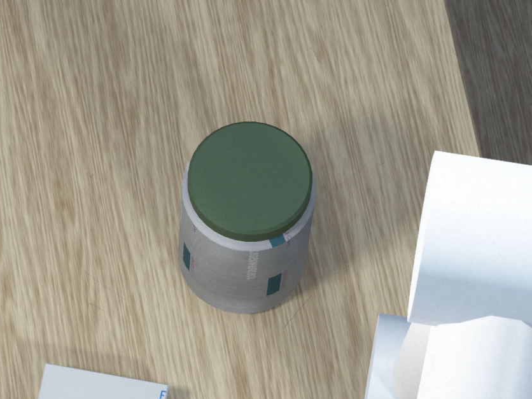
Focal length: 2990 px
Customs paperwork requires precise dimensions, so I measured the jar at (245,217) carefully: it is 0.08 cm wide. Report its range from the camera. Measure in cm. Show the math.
0.08 cm can't be right, so I'll go by the picture.
Actual size ≈ 8.4 cm
Endpoints: (180, 207), (311, 227)
Size in the image = √((311 − 180)² + (227 − 207)²) = 133 px
Distance = focal length × actual size ÷ size in the image = 2990 × 8.4 ÷ 133 = 188.8 cm
